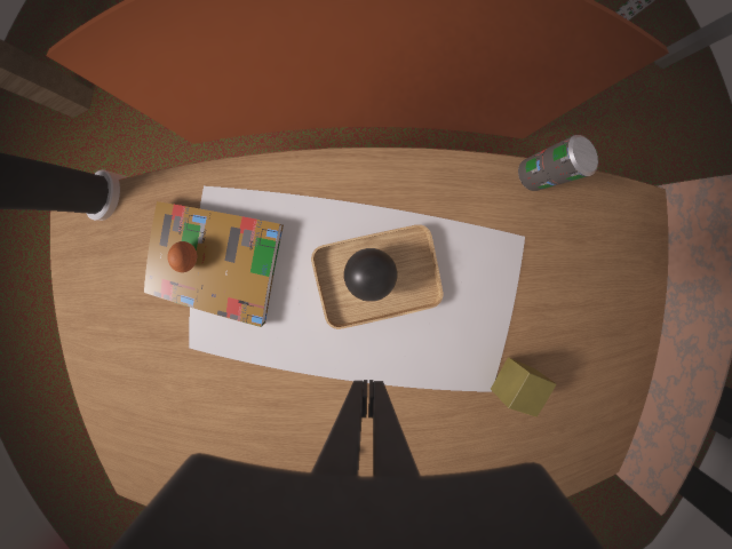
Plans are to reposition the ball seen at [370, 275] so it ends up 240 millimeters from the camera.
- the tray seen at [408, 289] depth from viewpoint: 407 millimeters
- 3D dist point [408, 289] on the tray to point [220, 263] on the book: 264 millimeters
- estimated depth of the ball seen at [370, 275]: 336 millimeters
